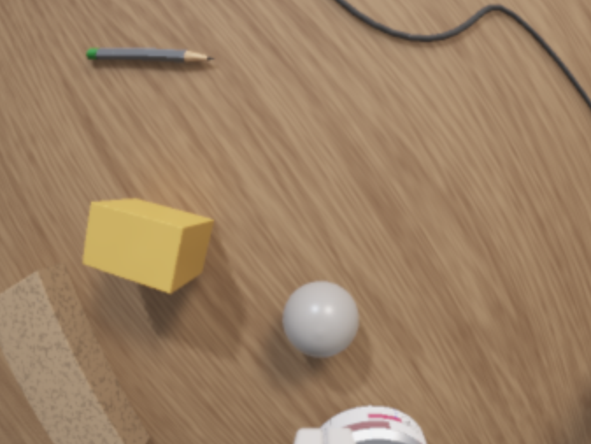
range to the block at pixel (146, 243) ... 17.6 cm.
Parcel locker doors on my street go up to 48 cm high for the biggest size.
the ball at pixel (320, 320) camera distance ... 18 cm.
